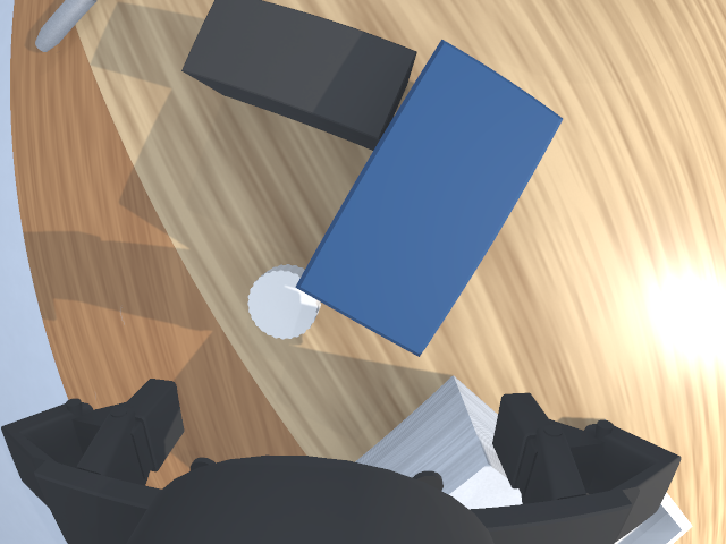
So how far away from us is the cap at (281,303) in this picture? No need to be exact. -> ~14 cm
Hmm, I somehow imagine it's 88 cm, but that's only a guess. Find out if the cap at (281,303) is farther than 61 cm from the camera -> No
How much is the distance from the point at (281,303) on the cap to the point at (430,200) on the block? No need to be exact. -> ~7 cm
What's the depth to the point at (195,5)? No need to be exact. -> ~13 cm
